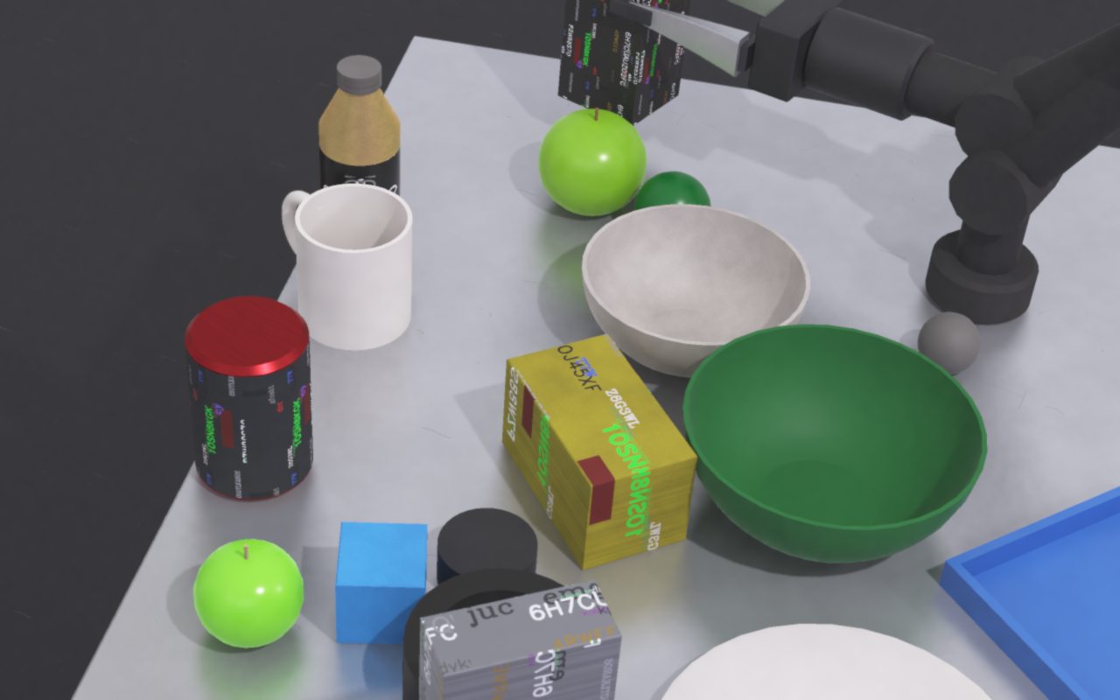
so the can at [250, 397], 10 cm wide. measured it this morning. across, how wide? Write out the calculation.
Physical size = 10.0 cm (your figure)
Answer: 10.0 cm
